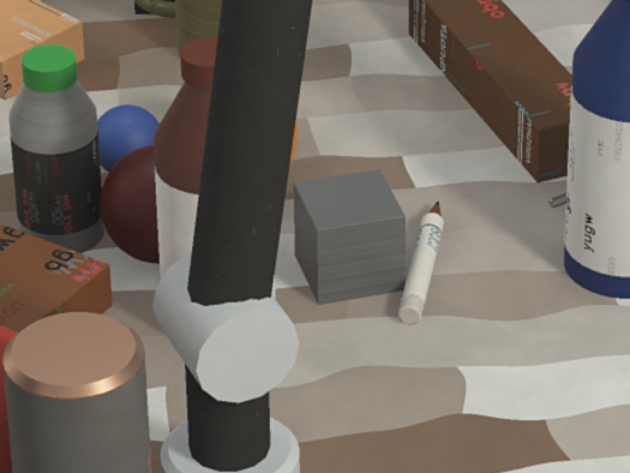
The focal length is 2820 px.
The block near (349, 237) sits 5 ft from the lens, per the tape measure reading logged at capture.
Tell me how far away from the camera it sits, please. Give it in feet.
5 ft, as you mentioned.
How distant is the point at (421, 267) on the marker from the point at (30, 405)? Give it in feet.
It comes to 1.1 ft.
